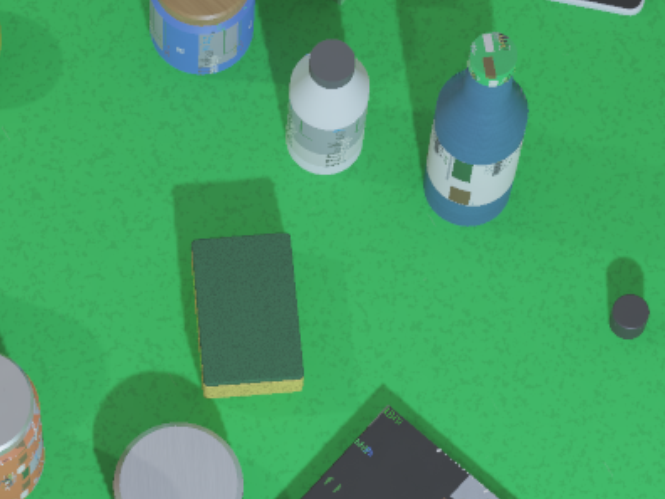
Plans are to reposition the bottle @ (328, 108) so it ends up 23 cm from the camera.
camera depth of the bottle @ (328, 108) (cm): 254
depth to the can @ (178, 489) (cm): 252
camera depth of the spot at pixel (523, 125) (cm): 250
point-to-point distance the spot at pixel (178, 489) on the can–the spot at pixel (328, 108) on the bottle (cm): 27
